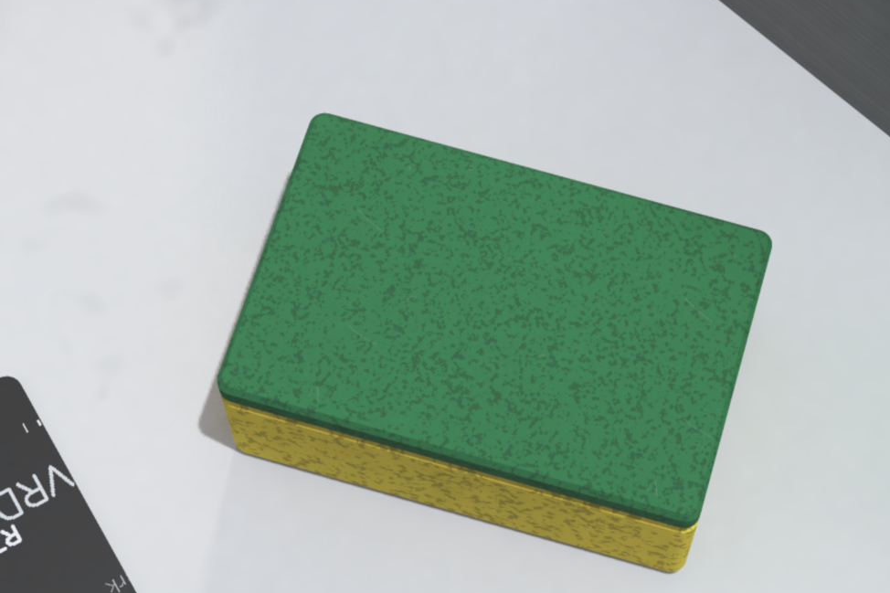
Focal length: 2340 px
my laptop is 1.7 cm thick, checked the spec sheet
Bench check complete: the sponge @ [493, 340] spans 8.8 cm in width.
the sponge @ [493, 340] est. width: 8.8 cm
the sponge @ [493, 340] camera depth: 41.7 cm
